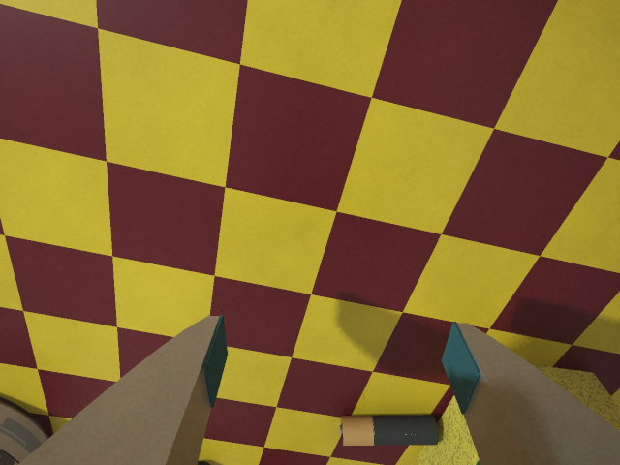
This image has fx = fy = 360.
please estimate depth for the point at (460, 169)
126 millimeters.

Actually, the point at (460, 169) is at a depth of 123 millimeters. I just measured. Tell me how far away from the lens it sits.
123 millimeters.

